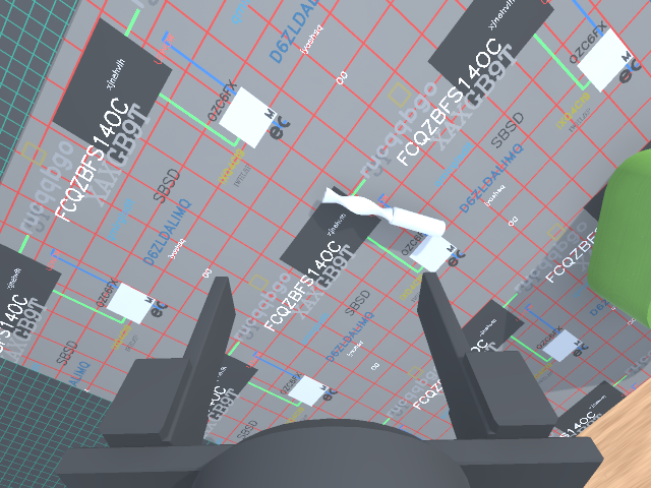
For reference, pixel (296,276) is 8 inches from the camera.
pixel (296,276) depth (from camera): 8 inches
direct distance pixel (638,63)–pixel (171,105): 8.7 inches
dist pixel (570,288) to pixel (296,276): 6.6 inches
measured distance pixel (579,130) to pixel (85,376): 12.1 inches
